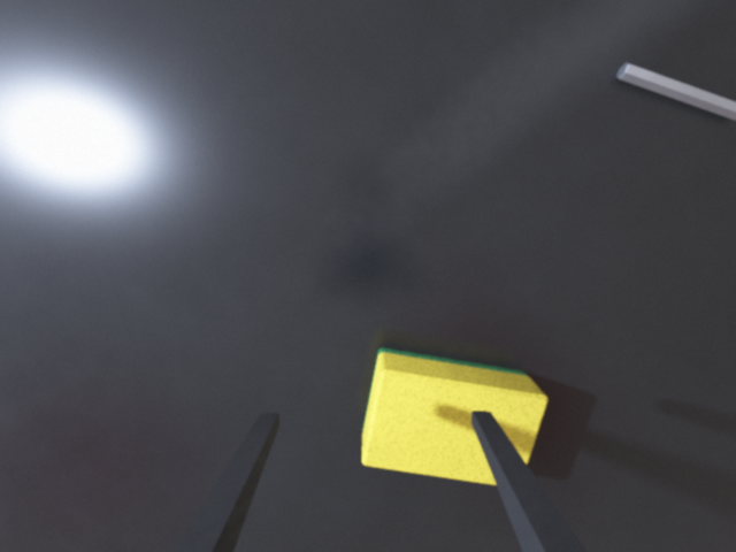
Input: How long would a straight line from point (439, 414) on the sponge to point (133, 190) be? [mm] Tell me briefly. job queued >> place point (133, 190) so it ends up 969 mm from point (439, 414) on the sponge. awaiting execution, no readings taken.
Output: ~222 mm
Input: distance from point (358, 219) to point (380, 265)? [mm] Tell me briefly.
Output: Just about 31 mm.
